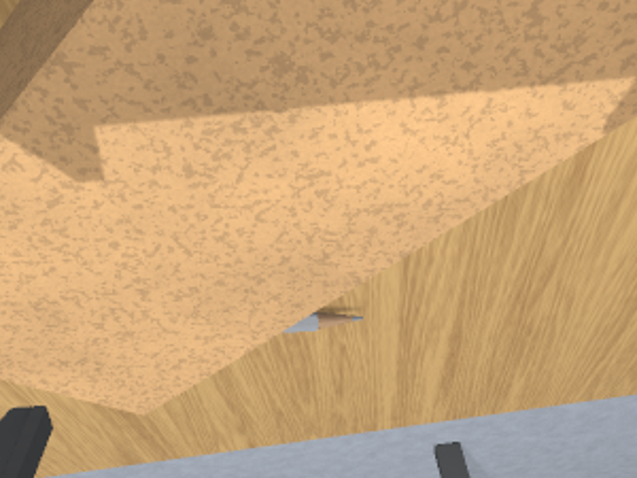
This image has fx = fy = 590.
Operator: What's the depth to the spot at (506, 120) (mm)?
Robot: roughly 106 mm
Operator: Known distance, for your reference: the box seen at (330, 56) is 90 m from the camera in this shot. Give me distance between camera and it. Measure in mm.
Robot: It looks closer to 90 mm, so I'd double-check that 90 m.
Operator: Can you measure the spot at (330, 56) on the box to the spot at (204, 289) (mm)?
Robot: roughly 66 mm
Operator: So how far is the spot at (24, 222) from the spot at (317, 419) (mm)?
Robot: roughly 306 mm
